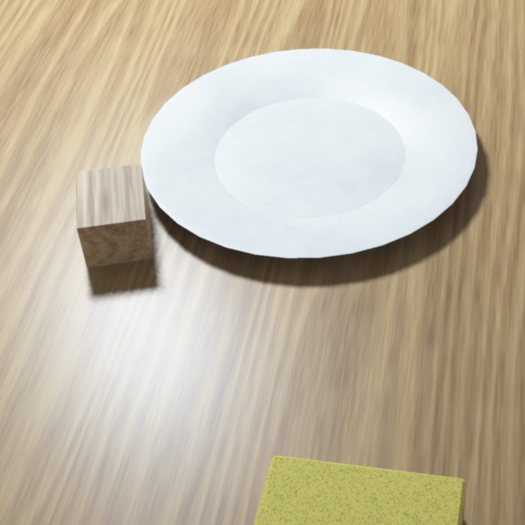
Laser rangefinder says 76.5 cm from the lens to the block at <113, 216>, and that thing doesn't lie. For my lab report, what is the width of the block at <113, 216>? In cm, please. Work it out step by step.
Depth = 76.5 cm, as given
Endpoints: (77, 220), (149, 211)
Size in the image = sqrt((149 - 77)^2 + (220 - 211)^2) = 73 px
Focal length: about 1140 px
Actual size = depth * size in the image / focal length = 76.5 * 73 / 1140 = 4.9 cm
